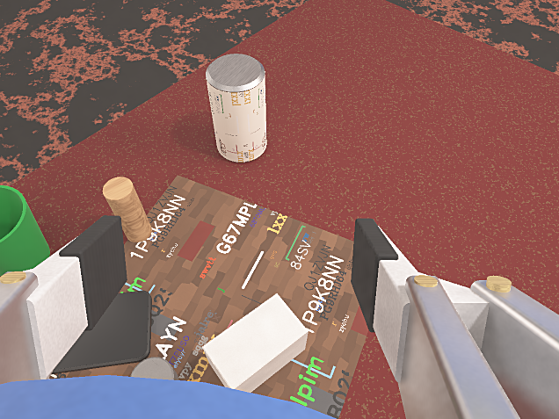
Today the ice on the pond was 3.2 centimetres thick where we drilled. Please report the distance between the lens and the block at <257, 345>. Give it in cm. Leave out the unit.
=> 36.6
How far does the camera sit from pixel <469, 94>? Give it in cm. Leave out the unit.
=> 63.9
